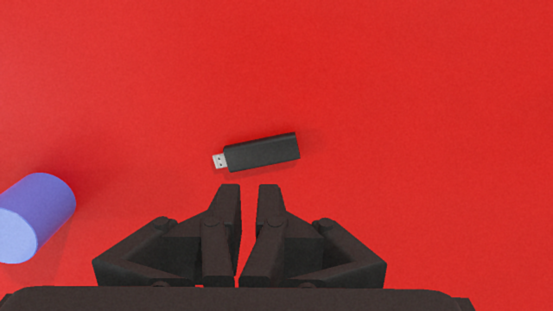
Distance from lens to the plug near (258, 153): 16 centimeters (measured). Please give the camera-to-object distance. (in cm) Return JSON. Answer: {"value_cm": 16}
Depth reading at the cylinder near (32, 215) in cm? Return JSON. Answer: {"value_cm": 15}
